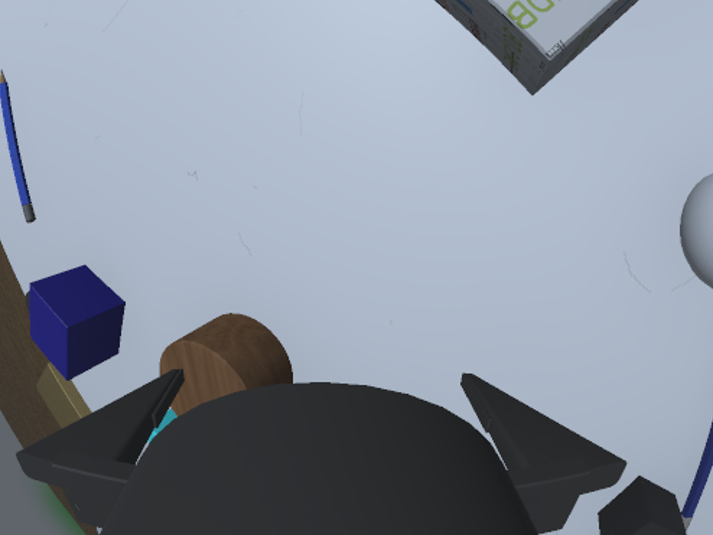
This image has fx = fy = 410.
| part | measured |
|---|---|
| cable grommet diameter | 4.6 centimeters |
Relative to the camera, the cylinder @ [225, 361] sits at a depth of 15.9 centimeters.
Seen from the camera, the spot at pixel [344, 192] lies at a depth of 16 centimeters.
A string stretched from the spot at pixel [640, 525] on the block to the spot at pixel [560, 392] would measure 7.3 centimeters.
